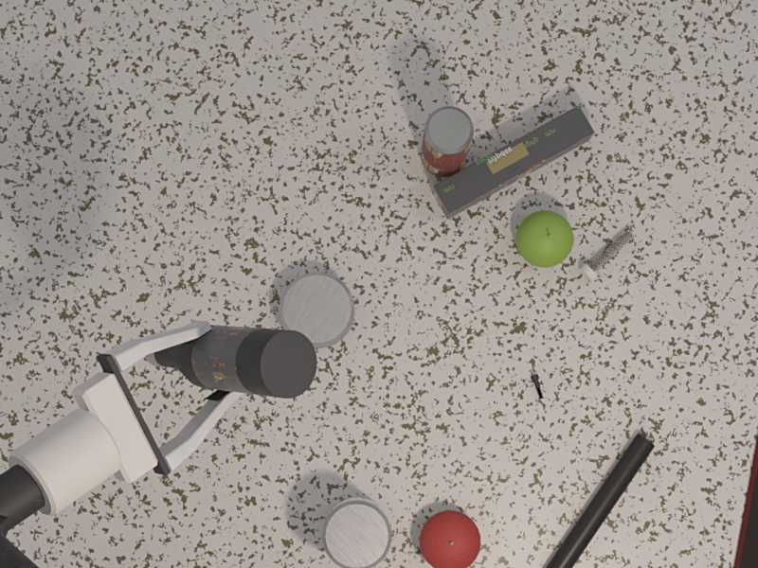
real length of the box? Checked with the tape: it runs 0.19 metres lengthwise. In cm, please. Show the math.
True span = 19.0 cm (your figure)
There's nothing to calculate: the length is 19.0 cm.
